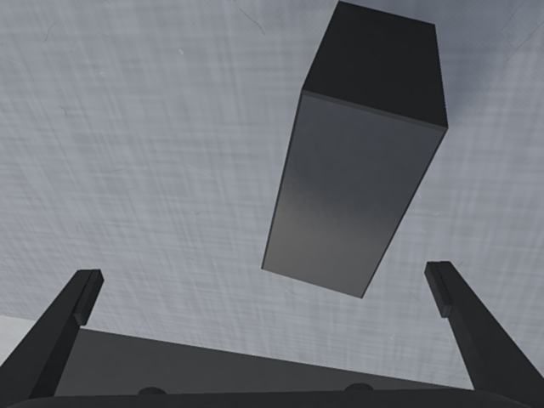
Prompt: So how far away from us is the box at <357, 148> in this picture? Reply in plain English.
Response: Maybe 10.5 centimeters.

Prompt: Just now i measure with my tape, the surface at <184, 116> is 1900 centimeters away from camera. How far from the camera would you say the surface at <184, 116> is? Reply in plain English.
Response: It looks closer to 19.9 centimeters, so I'd double-check that 1900 centimeters.

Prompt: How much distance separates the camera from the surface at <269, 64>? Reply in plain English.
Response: About 17.3 centimeters.

